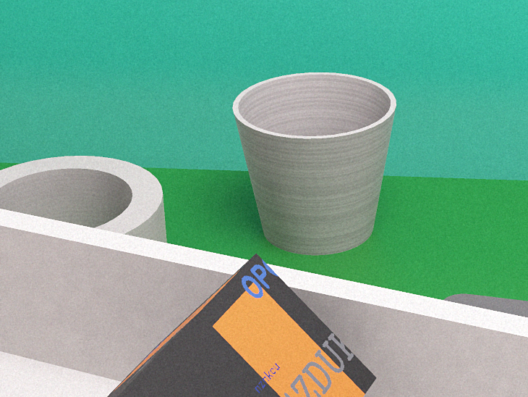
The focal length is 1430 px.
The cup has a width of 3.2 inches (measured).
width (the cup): 3.2 inches
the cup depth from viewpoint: 31 inches
